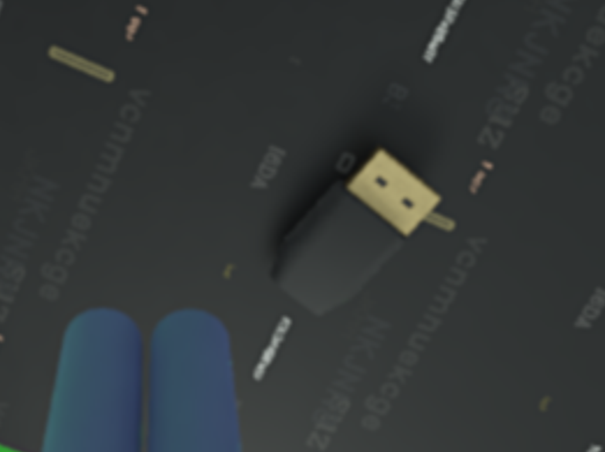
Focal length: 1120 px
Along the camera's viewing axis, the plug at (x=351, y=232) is 19.8 cm out.
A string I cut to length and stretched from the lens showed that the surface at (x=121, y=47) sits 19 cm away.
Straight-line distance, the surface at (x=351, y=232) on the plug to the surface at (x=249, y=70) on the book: 3.3 cm.
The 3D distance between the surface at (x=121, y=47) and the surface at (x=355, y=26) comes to 4 cm.
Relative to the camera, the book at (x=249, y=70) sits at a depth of 19.4 cm.
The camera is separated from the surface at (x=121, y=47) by 19 cm.
